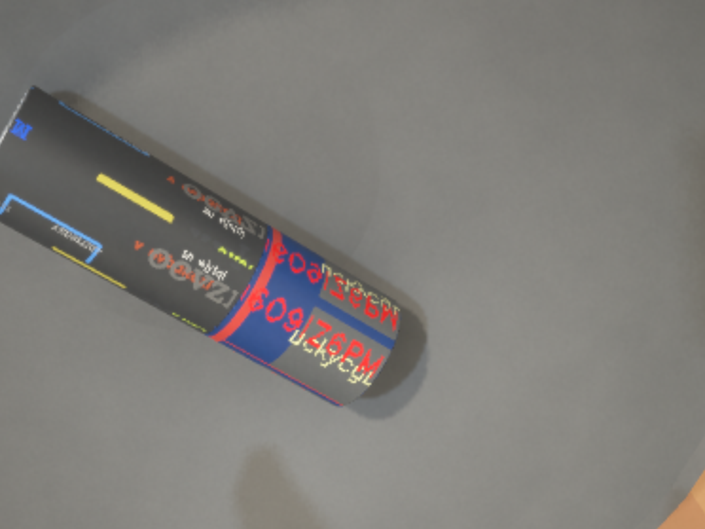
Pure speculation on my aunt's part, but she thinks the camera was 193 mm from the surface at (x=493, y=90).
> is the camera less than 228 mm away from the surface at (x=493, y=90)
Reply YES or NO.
YES.
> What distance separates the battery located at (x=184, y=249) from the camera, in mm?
165 mm.
